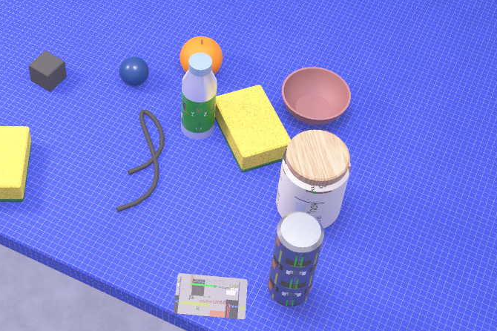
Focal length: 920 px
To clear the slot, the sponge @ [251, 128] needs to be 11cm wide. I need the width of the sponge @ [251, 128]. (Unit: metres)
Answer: ~0.08 m
